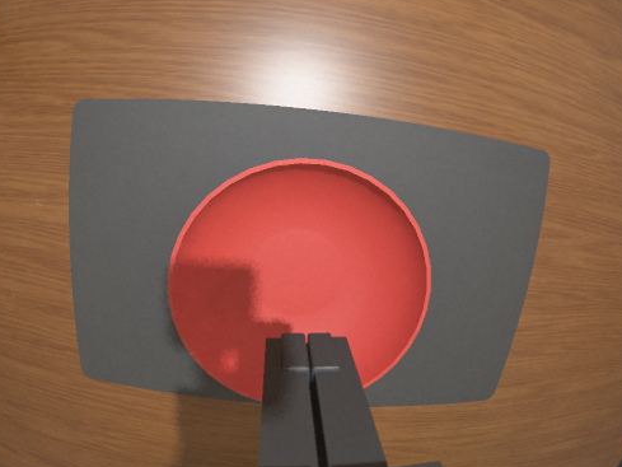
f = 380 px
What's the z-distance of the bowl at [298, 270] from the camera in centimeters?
I'd say 29.3 centimetres.
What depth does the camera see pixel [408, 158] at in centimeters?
Looks like 28.8 centimetres.
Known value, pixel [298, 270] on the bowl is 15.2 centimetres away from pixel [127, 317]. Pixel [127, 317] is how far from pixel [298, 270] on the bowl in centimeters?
15.2 centimetres, as you mentioned.
